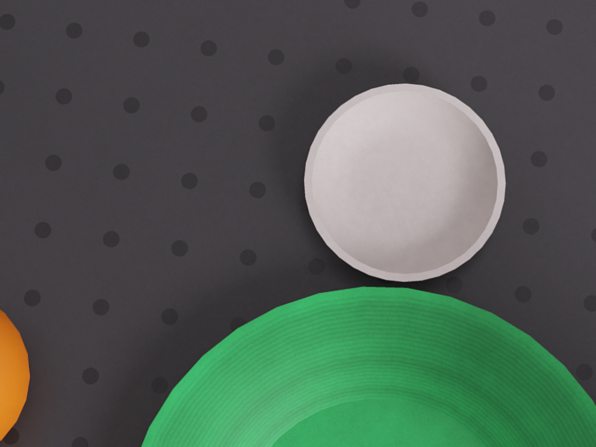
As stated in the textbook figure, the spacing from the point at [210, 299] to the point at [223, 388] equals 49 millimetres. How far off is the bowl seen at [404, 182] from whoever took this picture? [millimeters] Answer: That's 1010 millimetres.
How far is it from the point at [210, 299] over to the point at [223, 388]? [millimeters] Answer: Using the given value, 49 millimetres.
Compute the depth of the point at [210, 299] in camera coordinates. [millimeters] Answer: The depth is 1005 millimetres.
